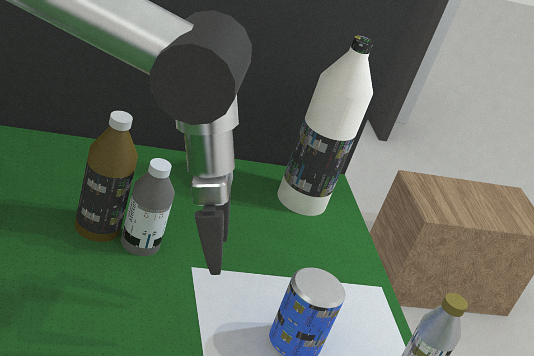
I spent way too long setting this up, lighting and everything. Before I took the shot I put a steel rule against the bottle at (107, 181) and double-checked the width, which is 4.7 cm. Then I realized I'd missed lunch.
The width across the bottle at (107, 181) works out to 4.7 cm.
